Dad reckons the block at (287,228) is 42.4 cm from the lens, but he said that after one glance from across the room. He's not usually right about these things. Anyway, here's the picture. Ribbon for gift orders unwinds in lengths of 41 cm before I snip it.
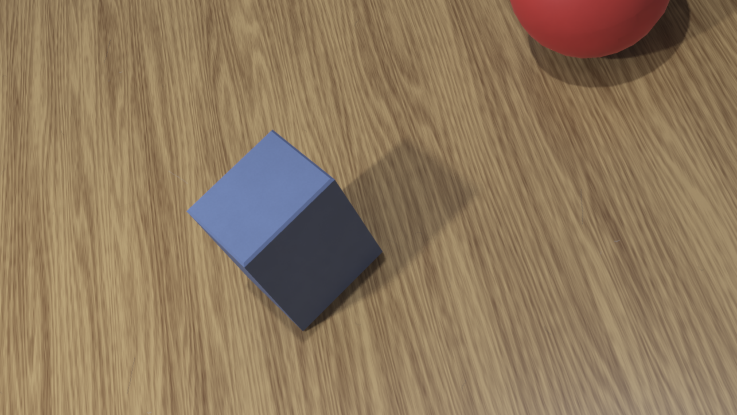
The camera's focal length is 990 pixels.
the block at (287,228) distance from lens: 45.2 cm
